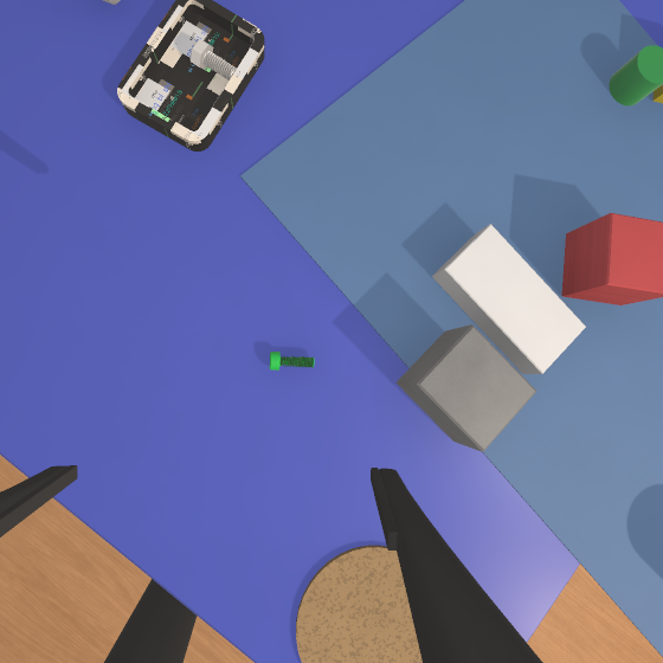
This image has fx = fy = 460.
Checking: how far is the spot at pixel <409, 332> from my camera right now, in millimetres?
331
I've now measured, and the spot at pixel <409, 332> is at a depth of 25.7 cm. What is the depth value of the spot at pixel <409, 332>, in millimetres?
257
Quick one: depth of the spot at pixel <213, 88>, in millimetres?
254
